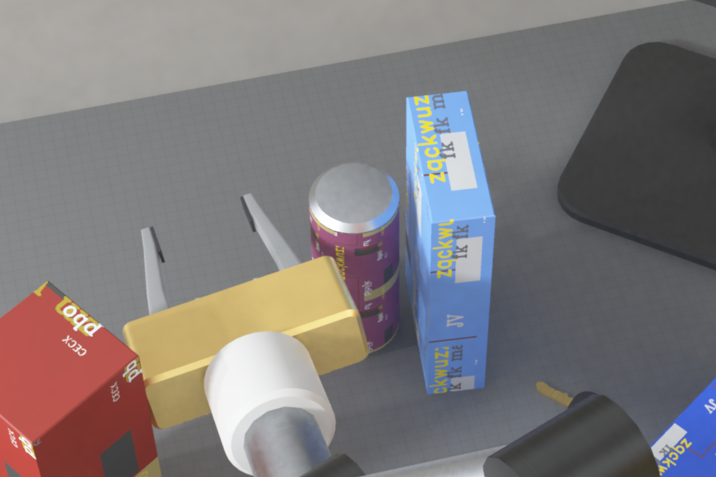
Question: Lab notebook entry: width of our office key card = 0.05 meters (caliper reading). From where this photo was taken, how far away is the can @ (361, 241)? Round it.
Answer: 1.15 meters.

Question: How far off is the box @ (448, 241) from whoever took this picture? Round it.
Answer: 1.1 meters.

